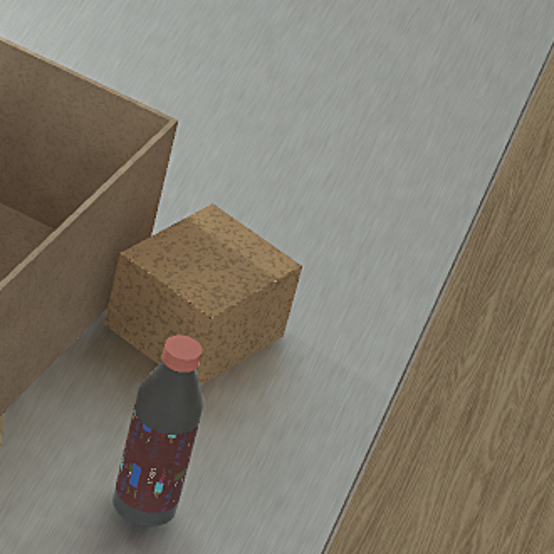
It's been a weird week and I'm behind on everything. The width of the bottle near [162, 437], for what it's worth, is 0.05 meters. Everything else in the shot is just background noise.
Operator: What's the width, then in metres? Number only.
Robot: 0.05
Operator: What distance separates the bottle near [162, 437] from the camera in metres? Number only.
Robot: 2.49
